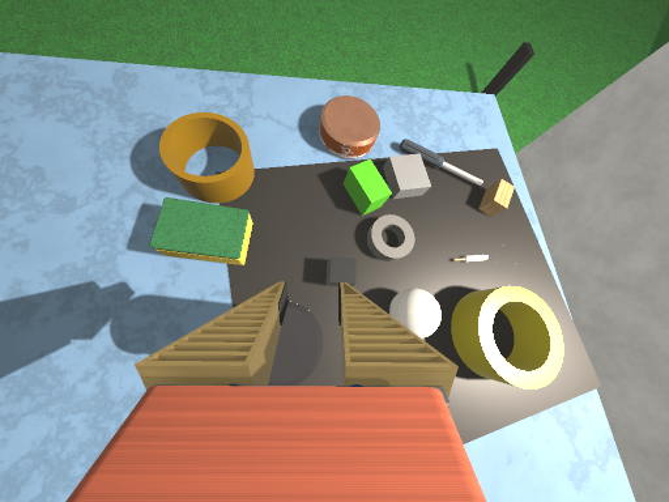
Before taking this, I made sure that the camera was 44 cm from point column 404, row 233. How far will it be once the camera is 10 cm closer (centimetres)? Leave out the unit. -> 34
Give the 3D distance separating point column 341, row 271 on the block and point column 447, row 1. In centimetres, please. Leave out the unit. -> 348.7
